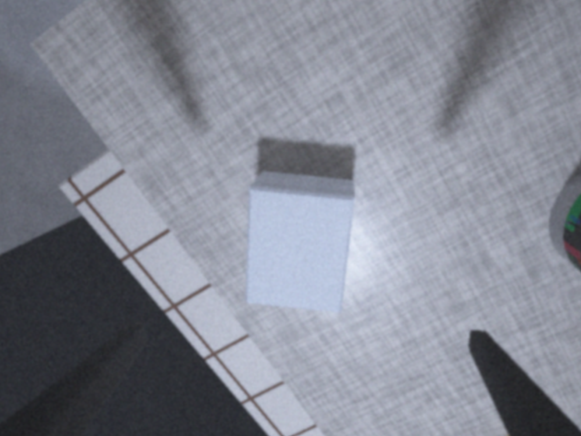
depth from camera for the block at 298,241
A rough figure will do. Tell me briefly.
The block at 298,241 is at a depth of 19 cm.
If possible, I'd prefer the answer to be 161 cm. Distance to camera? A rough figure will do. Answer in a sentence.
Relative to the camera, the block at 298,241 sits at a depth of 19 cm.
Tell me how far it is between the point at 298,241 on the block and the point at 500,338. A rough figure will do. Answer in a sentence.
Going straight from the point at 298,241 on the block to the point at 500,338 covers 15 cm.
